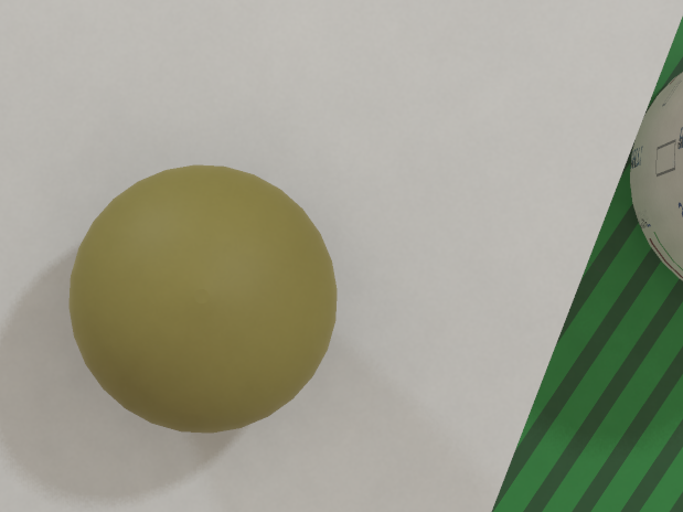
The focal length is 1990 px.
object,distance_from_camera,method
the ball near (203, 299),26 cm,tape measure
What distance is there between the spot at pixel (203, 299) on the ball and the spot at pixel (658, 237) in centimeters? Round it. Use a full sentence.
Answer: The distance from the spot at pixel (203, 299) on the ball to the spot at pixel (658, 237) is 28 cm.
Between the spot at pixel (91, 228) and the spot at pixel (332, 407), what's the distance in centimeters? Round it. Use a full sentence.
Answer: The 3D distance between the spot at pixel (91, 228) and the spot at pixel (332, 407) comes to 5 cm.
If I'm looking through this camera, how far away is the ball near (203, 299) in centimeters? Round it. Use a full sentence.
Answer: Measured from the camera, the ball near (203, 299) is 26 cm away.
